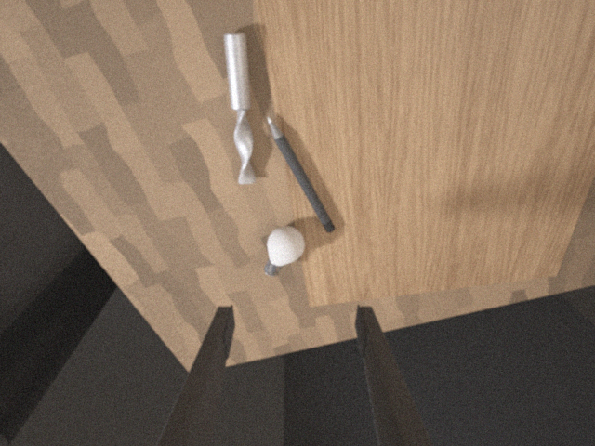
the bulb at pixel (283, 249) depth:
20.9 cm
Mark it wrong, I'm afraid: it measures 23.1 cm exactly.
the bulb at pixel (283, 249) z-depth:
23.1 cm
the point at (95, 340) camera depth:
132 cm
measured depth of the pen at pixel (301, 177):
22.3 cm
